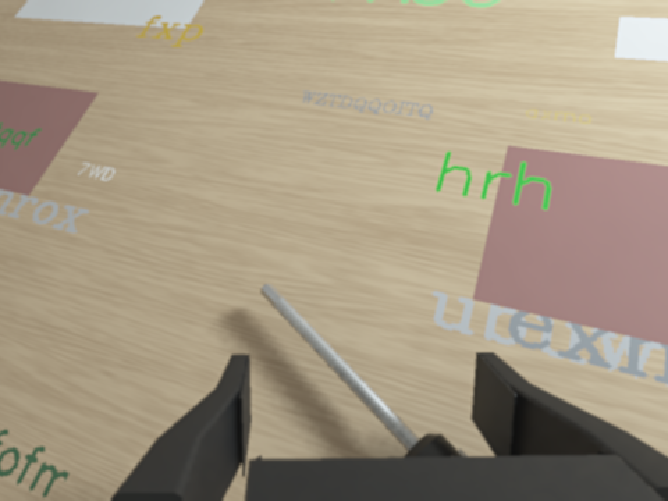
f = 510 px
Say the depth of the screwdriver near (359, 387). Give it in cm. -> 17.9 cm.
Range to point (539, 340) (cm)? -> 19.2 cm.
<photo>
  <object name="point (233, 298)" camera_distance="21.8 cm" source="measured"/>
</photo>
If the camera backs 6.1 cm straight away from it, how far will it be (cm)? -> 27.9 cm.
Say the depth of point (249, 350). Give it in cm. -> 20.5 cm.
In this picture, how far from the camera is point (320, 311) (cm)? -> 20.9 cm.
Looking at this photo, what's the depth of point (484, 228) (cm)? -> 21.7 cm.
